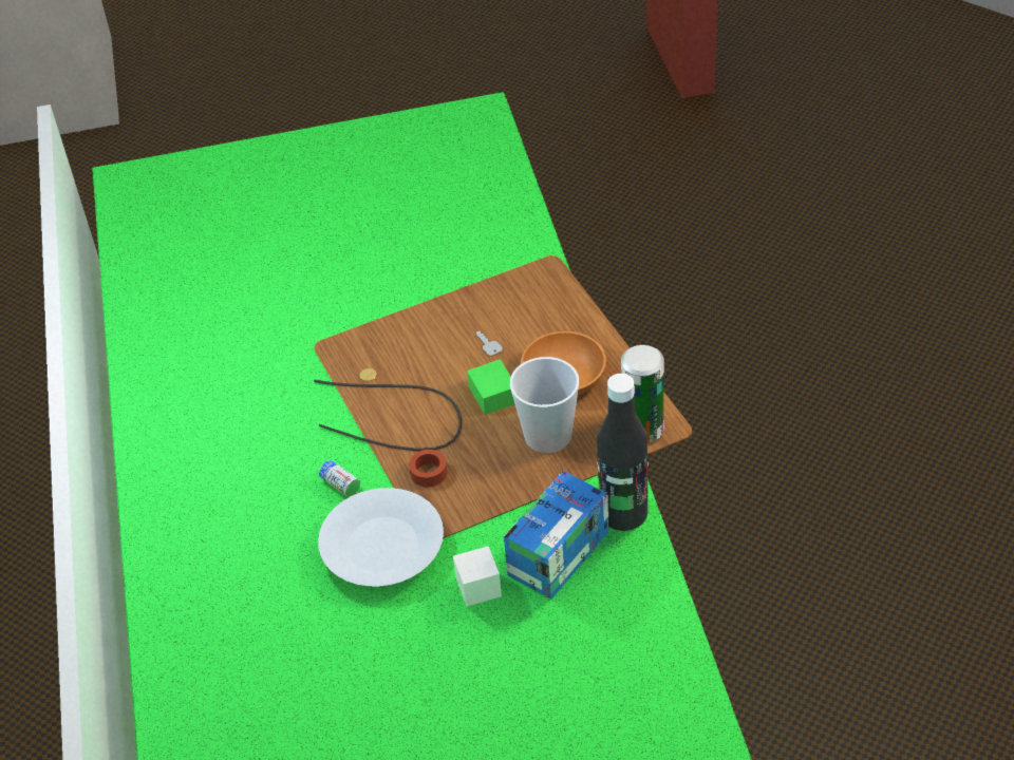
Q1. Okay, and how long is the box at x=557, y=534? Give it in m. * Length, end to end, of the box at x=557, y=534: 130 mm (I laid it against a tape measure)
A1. 0.13

